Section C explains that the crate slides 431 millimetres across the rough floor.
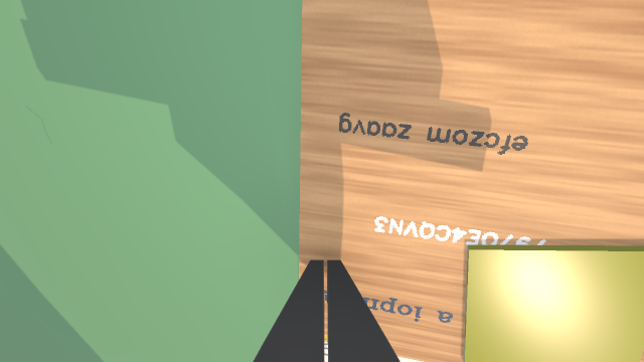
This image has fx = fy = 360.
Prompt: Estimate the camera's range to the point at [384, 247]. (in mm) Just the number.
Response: 126

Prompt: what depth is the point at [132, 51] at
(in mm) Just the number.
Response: 114

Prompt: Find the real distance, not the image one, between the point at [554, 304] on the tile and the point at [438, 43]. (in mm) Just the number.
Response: 92

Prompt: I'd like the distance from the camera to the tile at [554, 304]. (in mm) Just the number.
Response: 118

